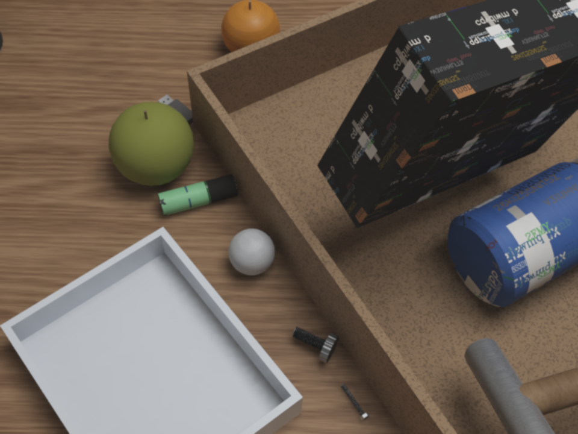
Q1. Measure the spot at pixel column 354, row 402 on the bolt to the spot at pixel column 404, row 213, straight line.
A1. 19 centimeters.

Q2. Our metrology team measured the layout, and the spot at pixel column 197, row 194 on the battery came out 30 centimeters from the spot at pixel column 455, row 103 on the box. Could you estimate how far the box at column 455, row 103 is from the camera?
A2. 50.2 centimeters.

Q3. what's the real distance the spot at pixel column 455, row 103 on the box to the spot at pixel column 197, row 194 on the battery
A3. 30 centimeters.

